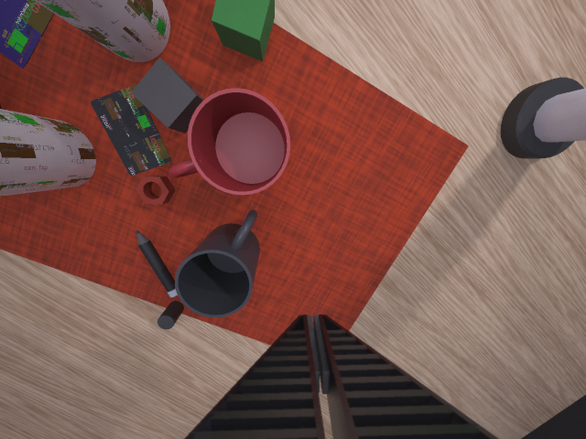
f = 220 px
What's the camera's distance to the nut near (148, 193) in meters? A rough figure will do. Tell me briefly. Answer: 0.26 metres.
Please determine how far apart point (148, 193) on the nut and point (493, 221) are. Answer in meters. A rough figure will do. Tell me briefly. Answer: They're about 0.46 metres apart.
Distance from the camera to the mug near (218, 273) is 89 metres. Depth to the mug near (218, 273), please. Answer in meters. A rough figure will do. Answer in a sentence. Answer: I think there's been a mix-up: it looks like 0.29 metres, not 89 metres.
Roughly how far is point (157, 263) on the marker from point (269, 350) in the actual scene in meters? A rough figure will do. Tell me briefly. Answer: Estimated: 0.26 metres.
